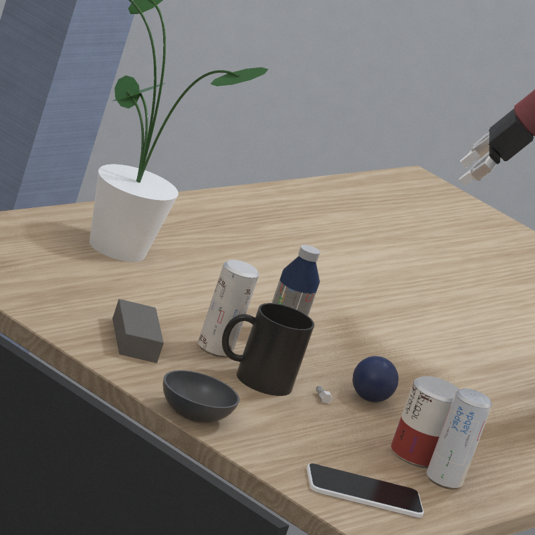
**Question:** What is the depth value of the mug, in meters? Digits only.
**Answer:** 4.13

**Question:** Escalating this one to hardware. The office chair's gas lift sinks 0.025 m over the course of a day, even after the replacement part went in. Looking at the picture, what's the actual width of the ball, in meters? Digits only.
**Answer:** 0.06

